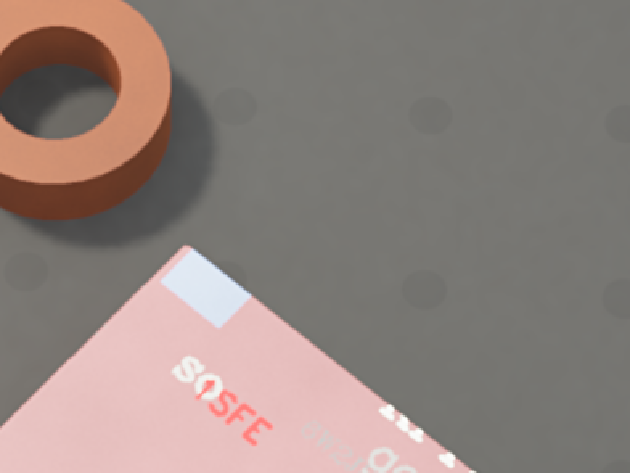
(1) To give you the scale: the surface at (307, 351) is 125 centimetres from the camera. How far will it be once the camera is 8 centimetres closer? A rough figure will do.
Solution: 117 centimetres
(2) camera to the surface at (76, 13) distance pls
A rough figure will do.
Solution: about 132 centimetres
